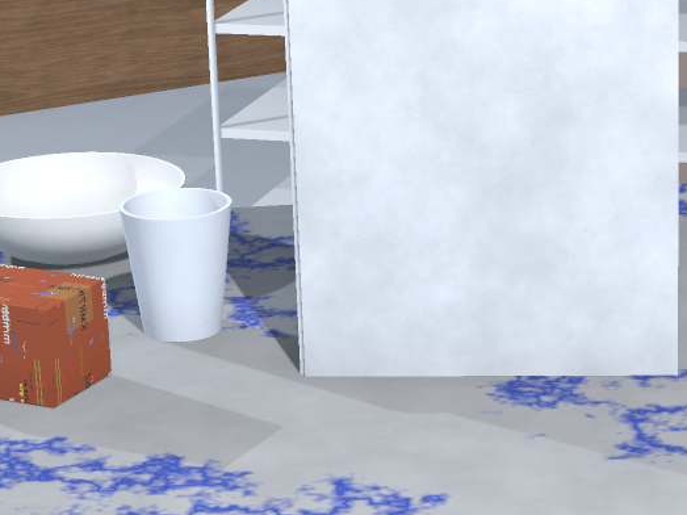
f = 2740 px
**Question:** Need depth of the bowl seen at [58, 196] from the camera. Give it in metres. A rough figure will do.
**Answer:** about 2.1 m

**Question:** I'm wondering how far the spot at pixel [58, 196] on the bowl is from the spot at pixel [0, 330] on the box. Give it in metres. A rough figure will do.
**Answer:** about 0.4 m

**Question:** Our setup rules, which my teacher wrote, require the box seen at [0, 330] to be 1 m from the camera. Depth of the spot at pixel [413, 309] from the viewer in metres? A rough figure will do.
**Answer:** about 1.8 m

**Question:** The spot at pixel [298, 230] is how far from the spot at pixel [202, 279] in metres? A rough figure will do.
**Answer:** about 0.1 m

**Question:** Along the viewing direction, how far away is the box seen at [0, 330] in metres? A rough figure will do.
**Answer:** about 1.7 m

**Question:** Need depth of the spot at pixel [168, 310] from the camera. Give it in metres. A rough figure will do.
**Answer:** about 1.8 m

